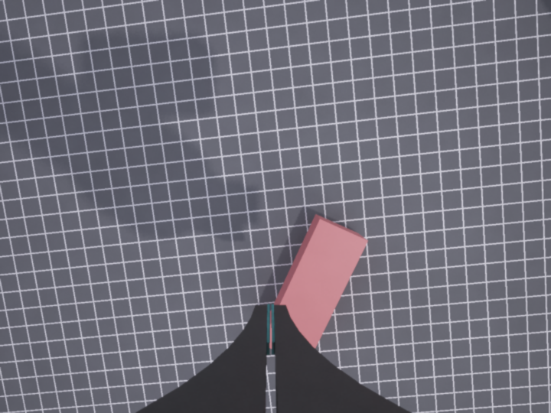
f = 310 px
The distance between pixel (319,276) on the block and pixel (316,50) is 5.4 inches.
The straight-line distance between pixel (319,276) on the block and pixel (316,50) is 5.4 inches.
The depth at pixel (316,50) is 7.5 inches.
